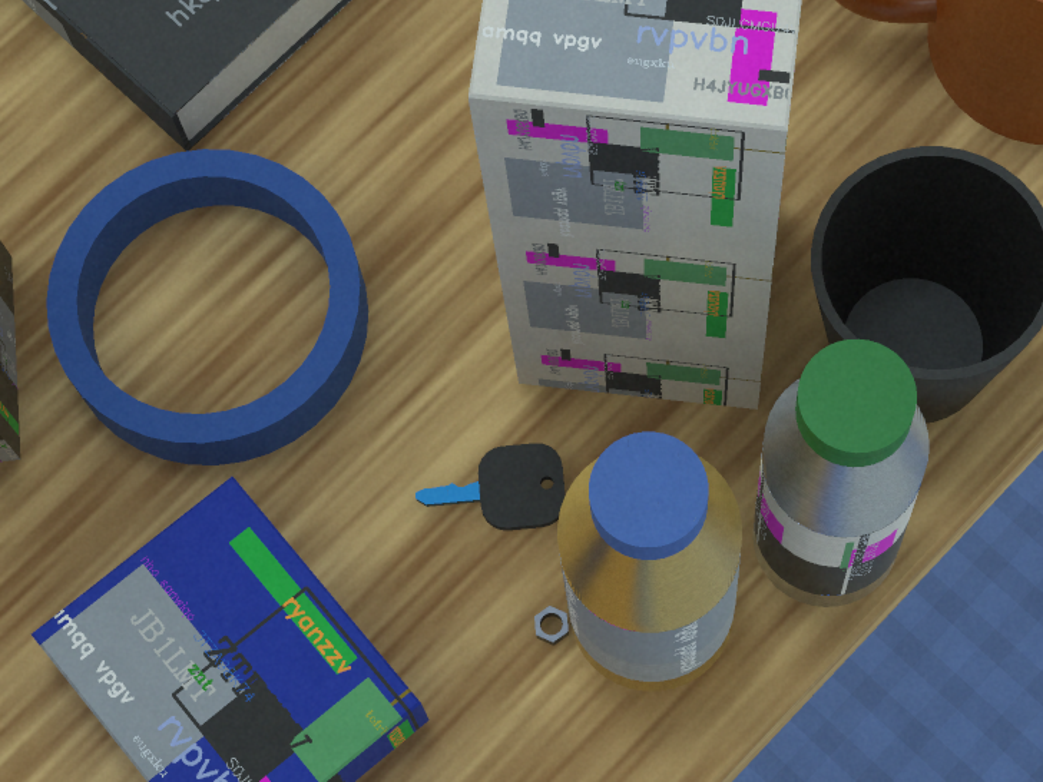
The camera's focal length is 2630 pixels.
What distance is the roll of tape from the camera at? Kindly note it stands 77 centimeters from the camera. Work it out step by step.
Depth = 77.0 cm (given)
Answer: 77.0 cm
